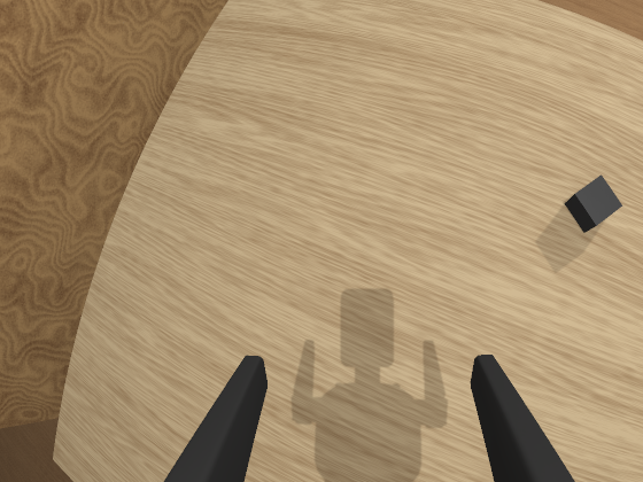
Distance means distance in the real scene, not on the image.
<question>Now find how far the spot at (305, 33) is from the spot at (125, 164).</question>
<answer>roughly 29 cm</answer>
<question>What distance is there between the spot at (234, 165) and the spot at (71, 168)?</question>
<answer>roughly 23 cm</answer>
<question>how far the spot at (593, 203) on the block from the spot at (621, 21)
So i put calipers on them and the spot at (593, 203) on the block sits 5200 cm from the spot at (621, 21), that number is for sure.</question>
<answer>It looks closer to 112 cm, so I'd double-check that 5200 cm.</answer>
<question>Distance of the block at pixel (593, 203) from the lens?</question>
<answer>roughly 24 cm</answer>
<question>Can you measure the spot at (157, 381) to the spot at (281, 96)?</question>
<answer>roughly 29 cm</answer>
